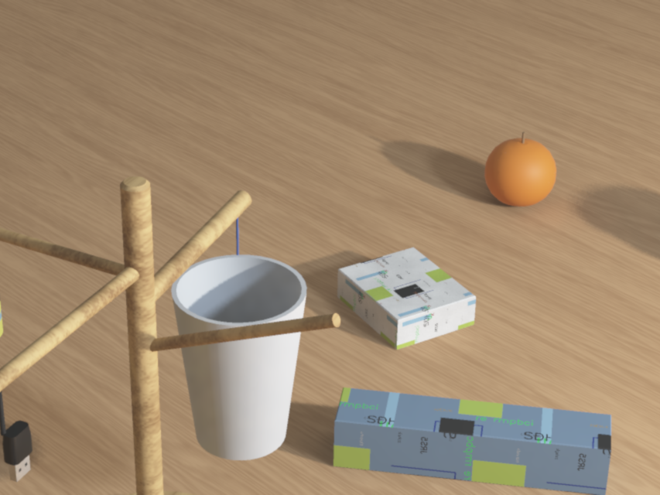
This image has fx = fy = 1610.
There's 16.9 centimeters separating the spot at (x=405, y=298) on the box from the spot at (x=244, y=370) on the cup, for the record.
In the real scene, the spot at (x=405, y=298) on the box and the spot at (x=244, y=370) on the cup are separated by 16.9 centimeters, point to point.
